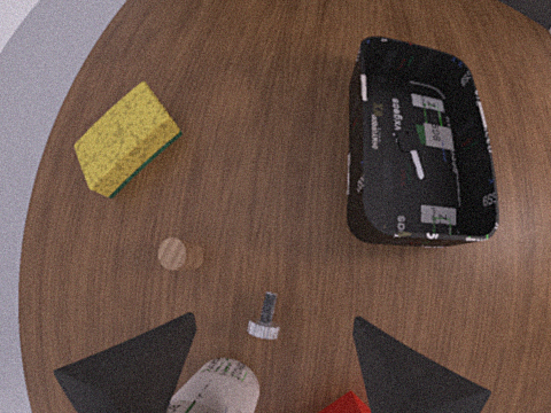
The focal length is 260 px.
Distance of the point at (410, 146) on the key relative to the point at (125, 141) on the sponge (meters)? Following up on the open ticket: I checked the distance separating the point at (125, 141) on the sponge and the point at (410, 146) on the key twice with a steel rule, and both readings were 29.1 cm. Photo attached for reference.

0.291 metres.

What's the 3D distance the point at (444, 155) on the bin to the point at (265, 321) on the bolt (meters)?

0.249 metres.

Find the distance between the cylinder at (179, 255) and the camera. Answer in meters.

0.201 metres.

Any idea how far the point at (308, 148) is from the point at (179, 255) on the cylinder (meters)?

0.157 metres.

